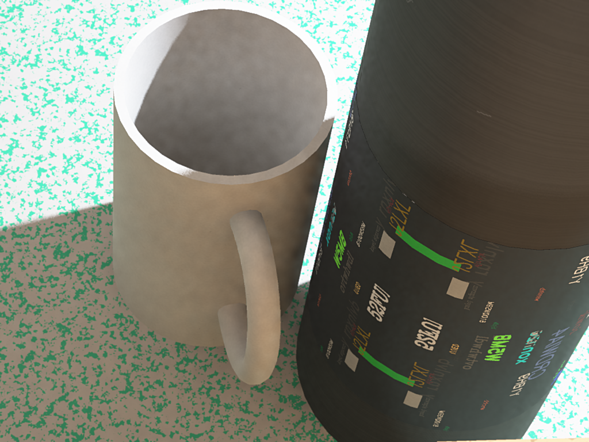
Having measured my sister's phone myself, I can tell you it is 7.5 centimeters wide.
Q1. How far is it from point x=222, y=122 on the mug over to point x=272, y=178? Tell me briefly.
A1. About 8.7 centimeters, straight-line.

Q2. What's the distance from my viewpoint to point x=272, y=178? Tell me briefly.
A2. The depth is 45.2 centimeters.

